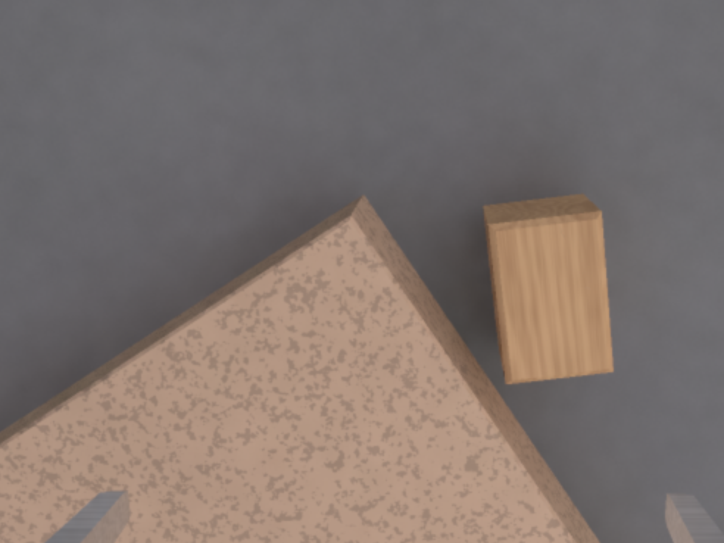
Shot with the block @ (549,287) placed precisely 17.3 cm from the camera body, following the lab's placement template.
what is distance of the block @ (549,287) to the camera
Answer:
17.3 cm
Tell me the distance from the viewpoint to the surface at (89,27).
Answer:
19.6 cm
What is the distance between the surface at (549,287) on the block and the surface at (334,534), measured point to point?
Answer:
7.5 cm
